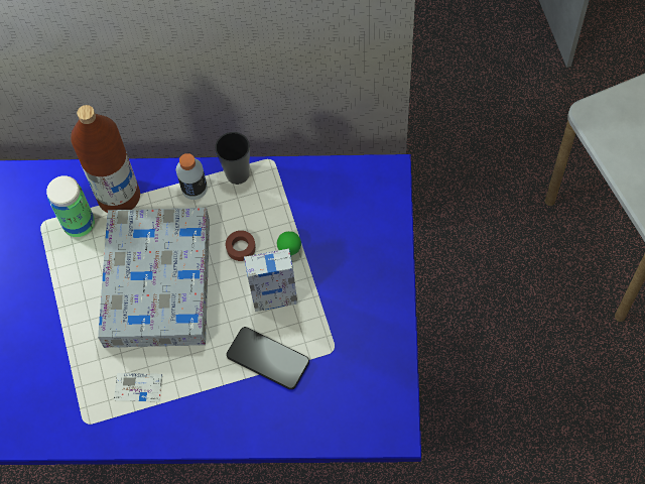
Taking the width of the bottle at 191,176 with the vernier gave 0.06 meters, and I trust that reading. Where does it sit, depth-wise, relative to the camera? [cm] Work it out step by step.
True size = 6.0 cm (given)
Opposite edges: (179, 179), (203, 173)
Size in the image = √((203 - 179)² + (179 - 173)²) = 25 px
Focal length ≈ 1180 px
Distance = focal length · true size / size in the image = 1180 · 6.0 / 25 = 283.2 cm
